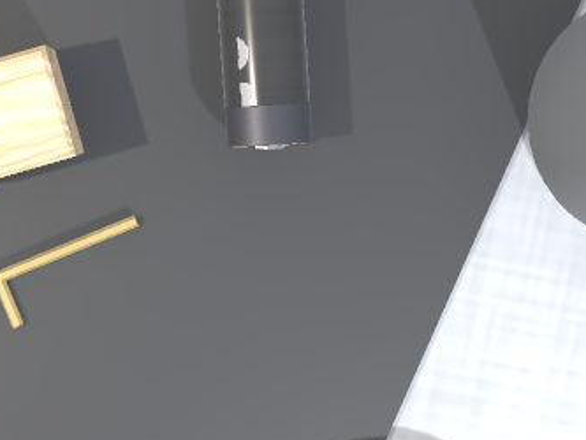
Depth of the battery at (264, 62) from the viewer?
approximately 12.7 inches
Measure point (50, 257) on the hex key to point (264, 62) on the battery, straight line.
approximately 3.6 inches
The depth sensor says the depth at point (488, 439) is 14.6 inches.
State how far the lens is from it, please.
14.6 inches
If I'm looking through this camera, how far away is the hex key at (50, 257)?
approximately 13.6 inches
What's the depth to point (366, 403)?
approximately 14.3 inches
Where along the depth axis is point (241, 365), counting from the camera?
approximately 14.1 inches
